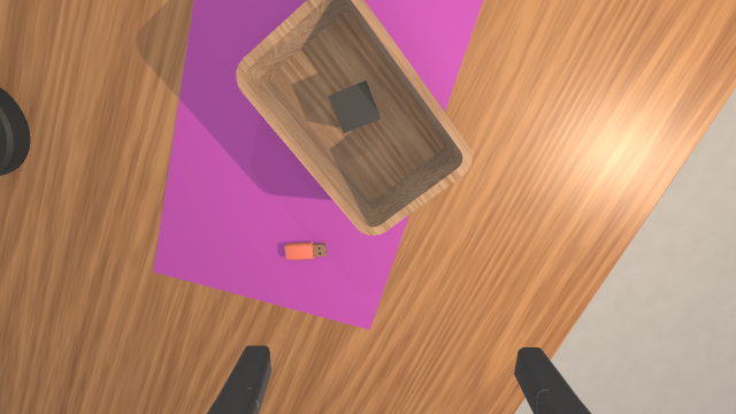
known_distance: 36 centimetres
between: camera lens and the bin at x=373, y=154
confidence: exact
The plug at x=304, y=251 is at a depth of 38.3 centimetres.
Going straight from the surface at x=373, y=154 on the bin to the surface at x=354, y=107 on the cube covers 5.5 centimetres.
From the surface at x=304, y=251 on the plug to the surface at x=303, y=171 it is 7.5 centimetres.
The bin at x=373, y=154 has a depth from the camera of 36 centimetres.
